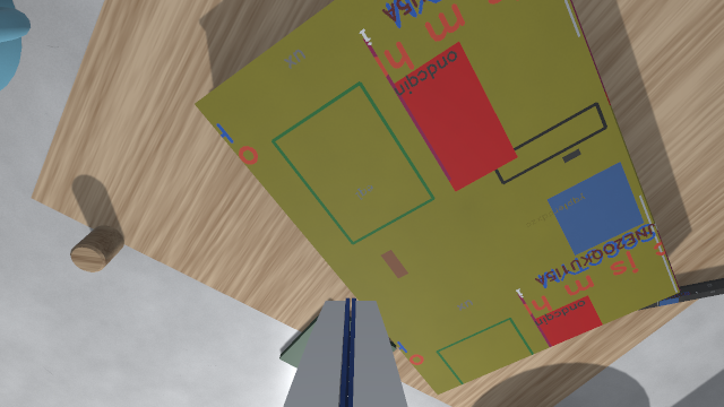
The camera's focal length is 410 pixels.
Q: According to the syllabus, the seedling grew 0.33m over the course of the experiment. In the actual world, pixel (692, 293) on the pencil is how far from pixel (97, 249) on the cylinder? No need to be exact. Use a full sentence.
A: Taking depth into account, pixel (692, 293) on the pencil and pixel (97, 249) on the cylinder are 0.36m apart.
